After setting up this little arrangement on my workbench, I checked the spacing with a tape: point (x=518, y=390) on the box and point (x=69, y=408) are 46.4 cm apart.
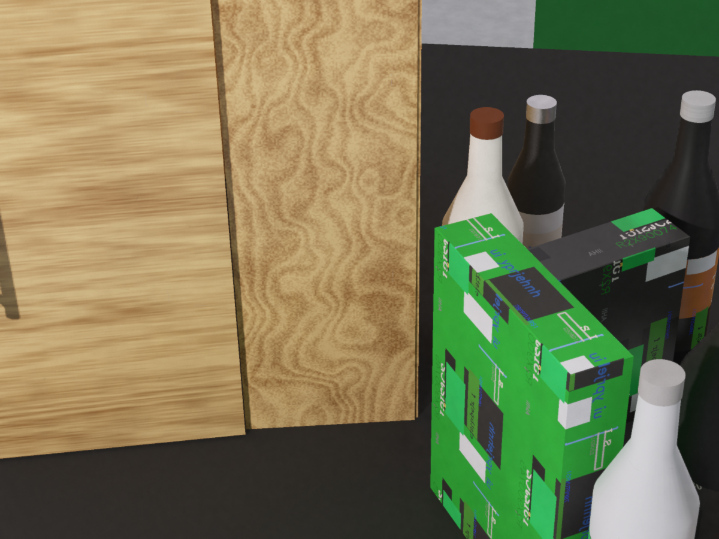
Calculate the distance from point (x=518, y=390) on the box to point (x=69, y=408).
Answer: No need to estimate: it's 46.4 cm.
